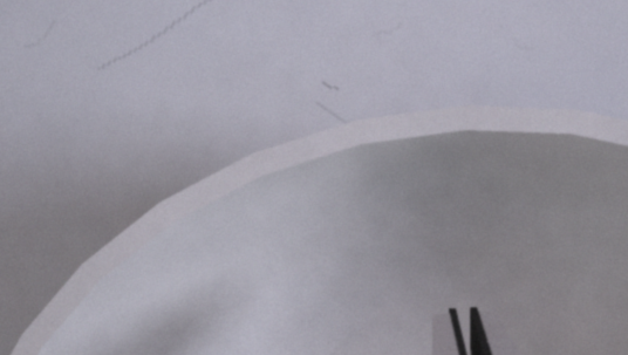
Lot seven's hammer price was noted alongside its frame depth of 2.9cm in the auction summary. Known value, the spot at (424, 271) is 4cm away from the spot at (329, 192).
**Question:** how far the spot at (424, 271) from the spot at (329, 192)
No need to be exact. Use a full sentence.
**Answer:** Measured point to point, the spot at (424, 271) and the spot at (329, 192) are 4cm apart.

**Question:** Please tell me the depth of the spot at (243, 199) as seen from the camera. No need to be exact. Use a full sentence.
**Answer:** The spot at (243, 199) has a depth from the camera of 10cm.

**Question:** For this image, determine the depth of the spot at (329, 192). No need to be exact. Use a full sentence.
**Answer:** Seen from the camera, the spot at (329, 192) lies at a depth of 12cm.

